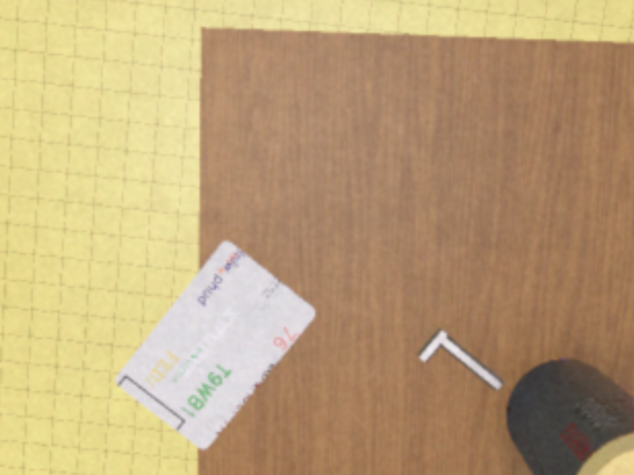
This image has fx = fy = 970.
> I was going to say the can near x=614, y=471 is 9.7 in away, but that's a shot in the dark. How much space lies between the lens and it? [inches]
In camera coordinates, the can near x=614, y=471 has a depth of 12.4 in.
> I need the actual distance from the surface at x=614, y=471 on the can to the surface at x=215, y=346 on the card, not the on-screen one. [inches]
Measured point to point, the surface at x=614, y=471 on the can and the surface at x=215, y=346 on the card are 7.9 in apart.
